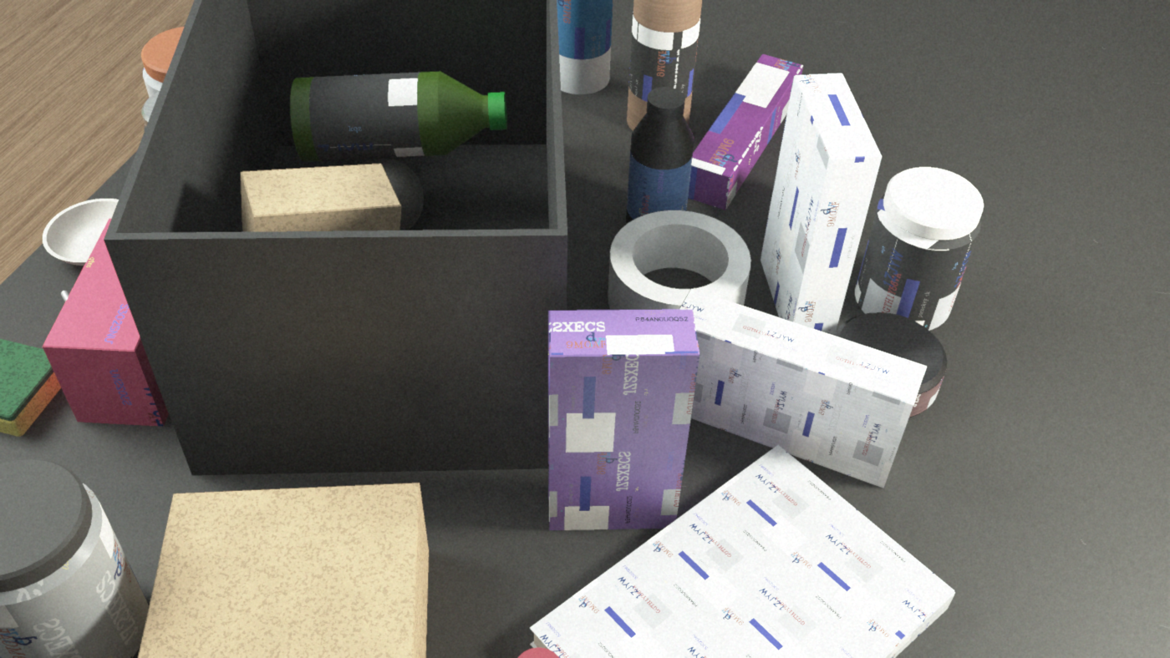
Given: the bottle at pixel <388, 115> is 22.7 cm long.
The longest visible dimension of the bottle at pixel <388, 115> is 22.7 cm.
